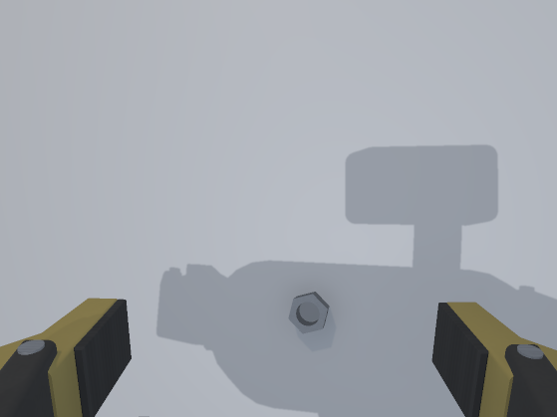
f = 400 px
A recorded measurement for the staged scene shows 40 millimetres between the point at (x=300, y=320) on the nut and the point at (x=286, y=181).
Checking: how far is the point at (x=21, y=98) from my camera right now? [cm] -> The depth is 14.2 centimetres.
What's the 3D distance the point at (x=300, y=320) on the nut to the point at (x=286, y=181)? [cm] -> It comes to 4 centimetres.
